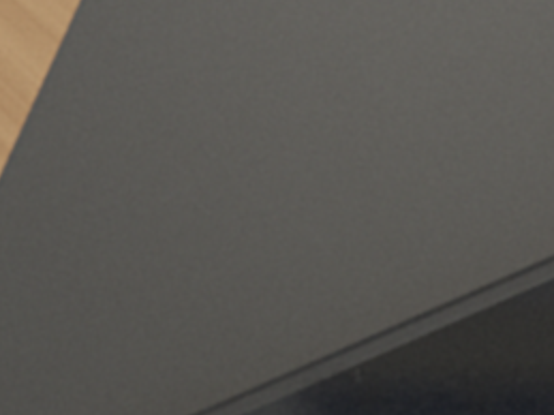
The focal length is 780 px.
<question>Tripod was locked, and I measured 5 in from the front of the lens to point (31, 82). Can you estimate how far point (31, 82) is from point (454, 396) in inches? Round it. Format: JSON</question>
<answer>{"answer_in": 3}</answer>
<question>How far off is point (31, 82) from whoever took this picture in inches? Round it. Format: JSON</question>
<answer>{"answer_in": 5}</answer>
